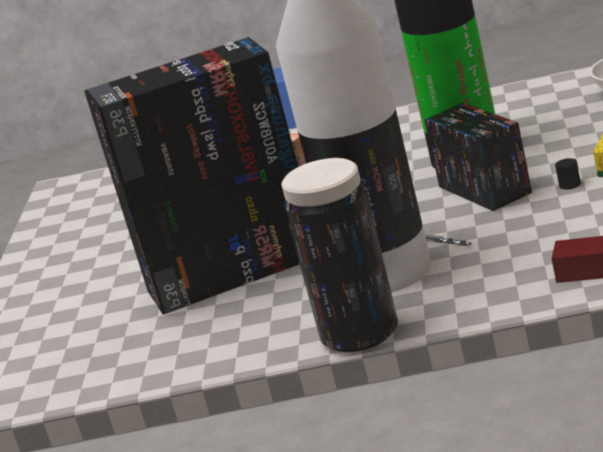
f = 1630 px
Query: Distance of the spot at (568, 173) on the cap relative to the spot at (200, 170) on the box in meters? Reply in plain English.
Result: About 0.4 m apart.
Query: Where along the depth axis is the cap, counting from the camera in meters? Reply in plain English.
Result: It's roughly 1.6 m from the lens.
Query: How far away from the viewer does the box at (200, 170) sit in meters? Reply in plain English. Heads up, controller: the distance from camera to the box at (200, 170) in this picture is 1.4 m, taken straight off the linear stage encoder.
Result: 1.4 m, as you mentioned.
